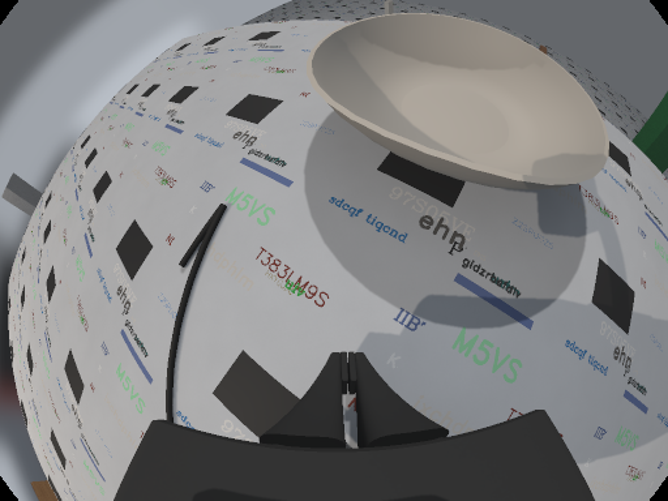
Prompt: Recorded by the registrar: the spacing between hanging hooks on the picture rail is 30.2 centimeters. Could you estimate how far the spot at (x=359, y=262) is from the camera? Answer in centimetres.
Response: 11.7

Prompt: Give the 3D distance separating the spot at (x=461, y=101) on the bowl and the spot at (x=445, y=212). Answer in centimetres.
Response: 9.9

